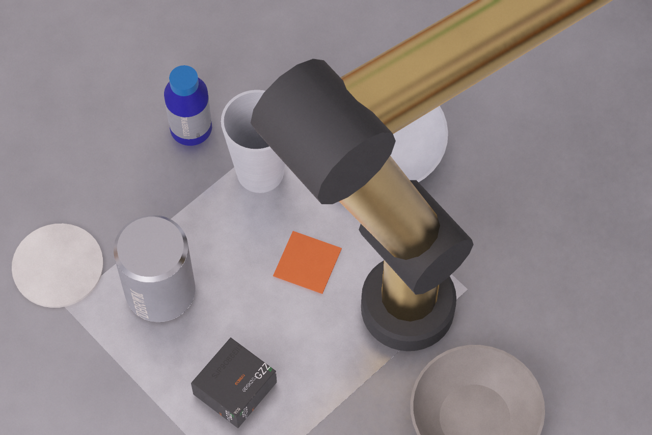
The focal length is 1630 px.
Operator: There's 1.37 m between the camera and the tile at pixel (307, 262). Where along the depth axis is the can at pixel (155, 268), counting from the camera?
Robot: roughly 1.27 m
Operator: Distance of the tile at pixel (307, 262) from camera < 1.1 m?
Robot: no
